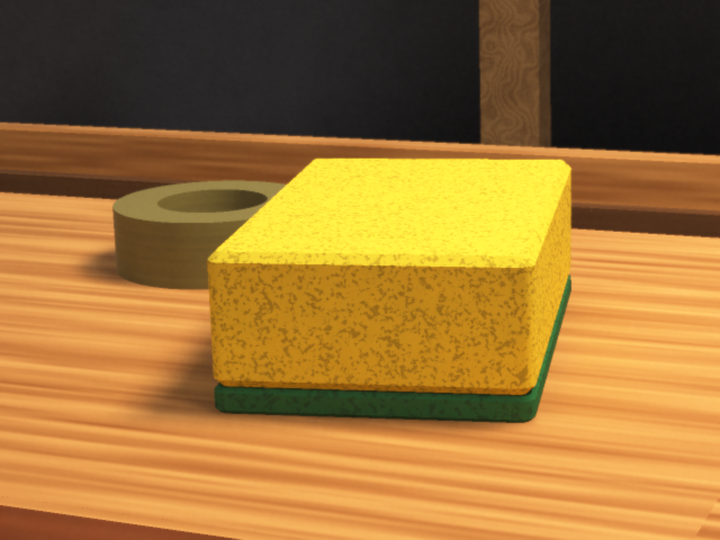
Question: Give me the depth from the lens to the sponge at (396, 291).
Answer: About 0.383 meters.

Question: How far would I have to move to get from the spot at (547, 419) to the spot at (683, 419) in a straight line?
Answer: About 0.029 meters.

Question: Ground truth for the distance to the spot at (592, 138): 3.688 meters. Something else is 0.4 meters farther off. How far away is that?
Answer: 4.088 meters.

